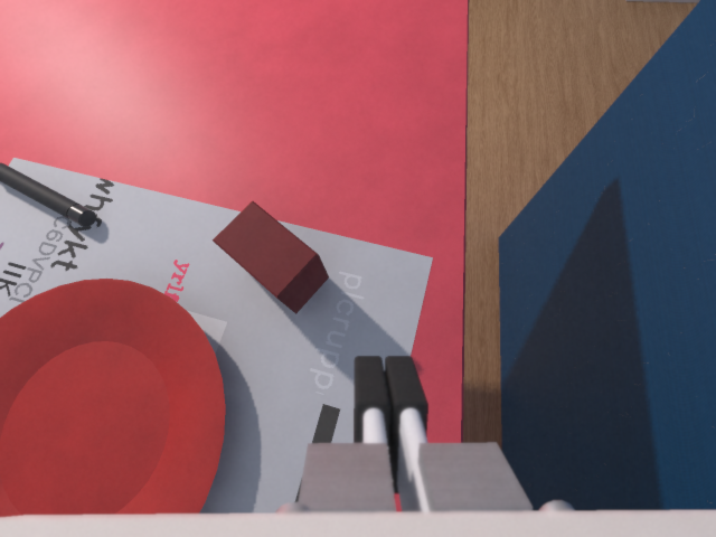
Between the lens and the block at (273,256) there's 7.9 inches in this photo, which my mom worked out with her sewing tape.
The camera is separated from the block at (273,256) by 7.9 inches.
